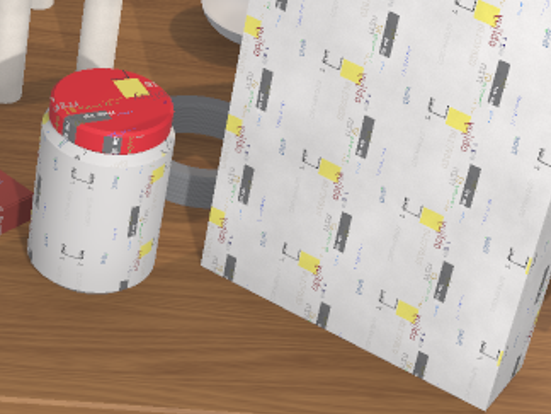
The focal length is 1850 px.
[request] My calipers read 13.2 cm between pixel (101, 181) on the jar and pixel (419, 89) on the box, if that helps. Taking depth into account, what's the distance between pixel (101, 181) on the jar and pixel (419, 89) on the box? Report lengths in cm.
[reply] 13.2 cm
